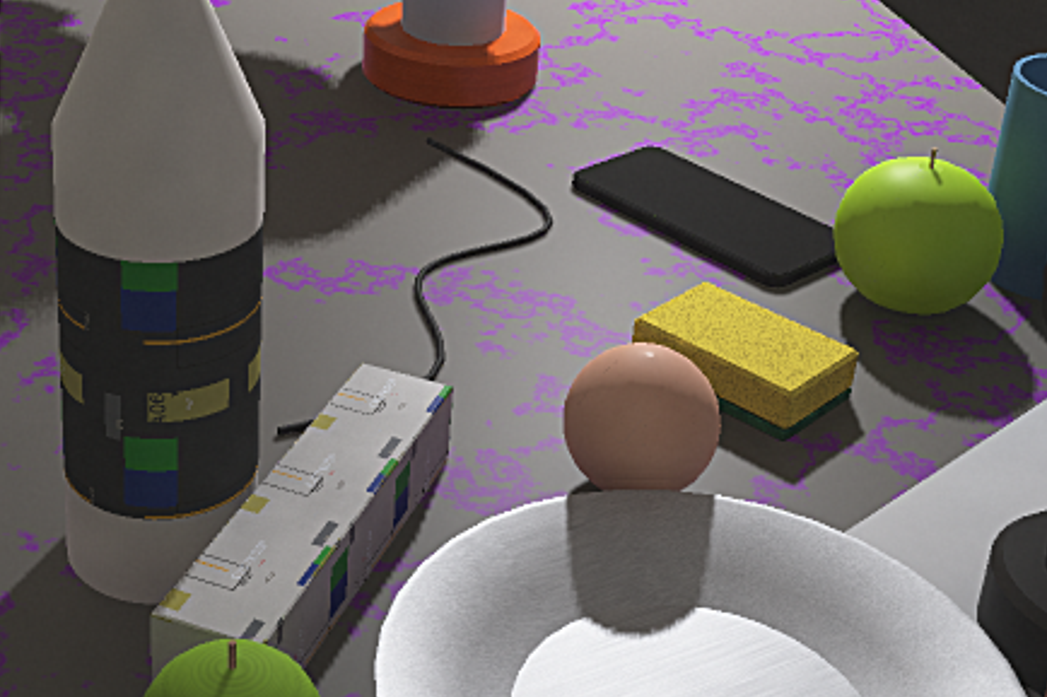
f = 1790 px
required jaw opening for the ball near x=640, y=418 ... 64 millimeters
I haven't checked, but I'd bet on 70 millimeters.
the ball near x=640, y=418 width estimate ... 64 millimeters
